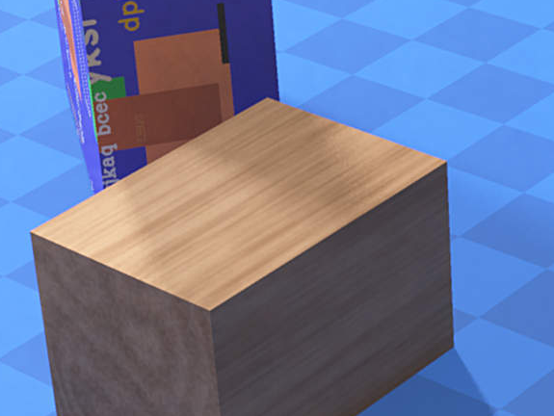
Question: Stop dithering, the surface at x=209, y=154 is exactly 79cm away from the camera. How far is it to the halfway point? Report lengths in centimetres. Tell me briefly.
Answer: That comes to 39.5cm.

